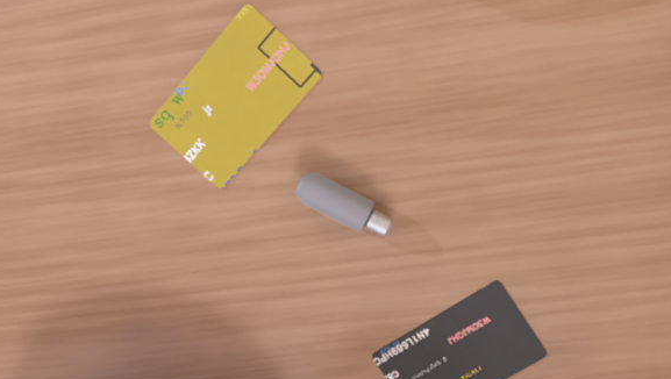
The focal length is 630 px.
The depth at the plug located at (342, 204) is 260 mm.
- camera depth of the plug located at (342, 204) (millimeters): 260
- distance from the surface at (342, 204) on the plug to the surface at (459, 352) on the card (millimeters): 88
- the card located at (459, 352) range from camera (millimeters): 281
